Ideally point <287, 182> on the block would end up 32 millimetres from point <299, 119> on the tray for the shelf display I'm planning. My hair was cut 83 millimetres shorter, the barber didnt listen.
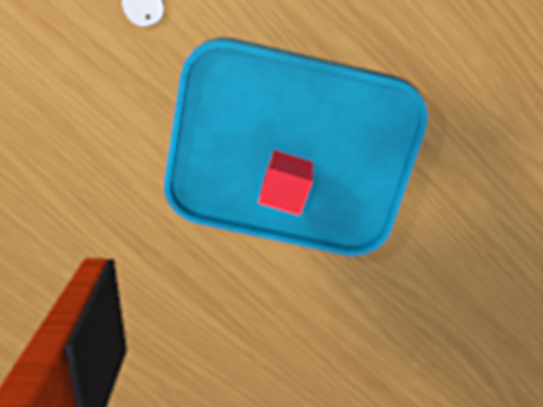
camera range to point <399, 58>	371 millimetres
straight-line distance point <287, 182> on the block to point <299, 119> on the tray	43 millimetres
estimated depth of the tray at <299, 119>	395 millimetres
